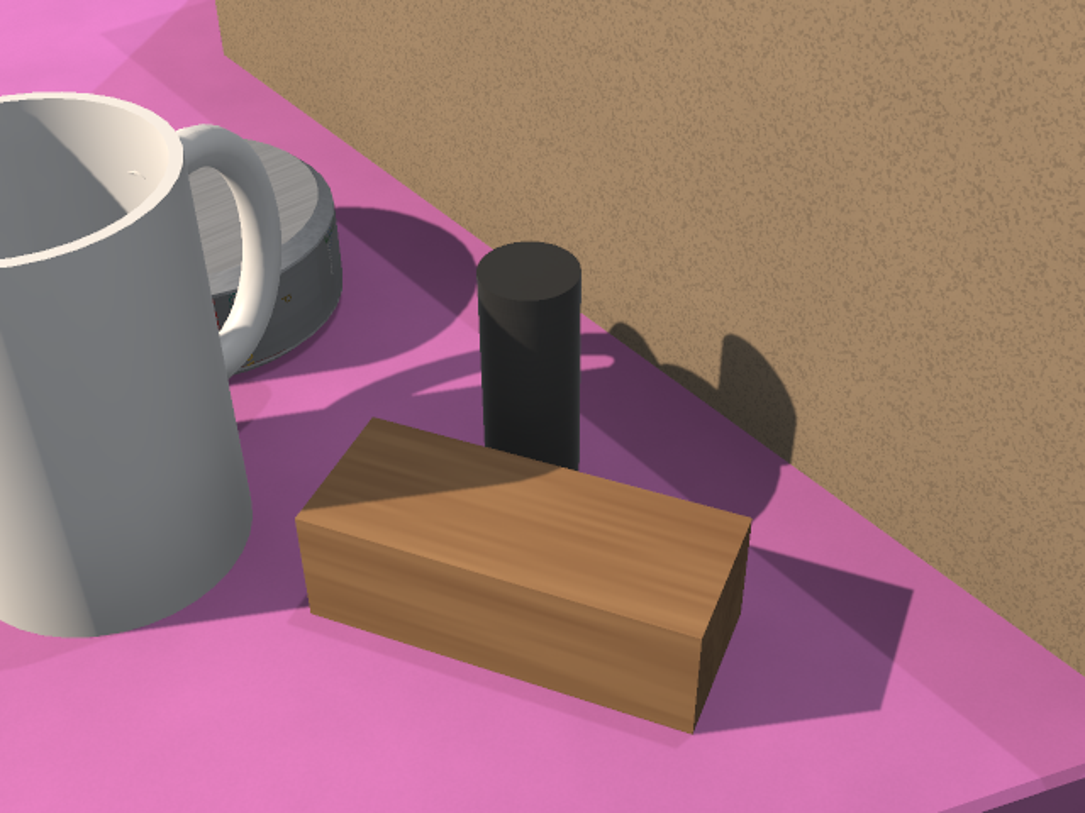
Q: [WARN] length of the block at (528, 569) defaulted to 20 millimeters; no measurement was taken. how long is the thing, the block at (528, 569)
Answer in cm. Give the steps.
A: Distance: about 31.7 cm
Endpoints: (313, 496), (733, 630)
Apparent size = sqrt((733 - 313)^2 + (630 - 496)^2) = 441 px
Focal length: about 1420 px
Actual size = distance * apparent size / focal length = 31.7 * 441 / 1420 = 9.8 cm
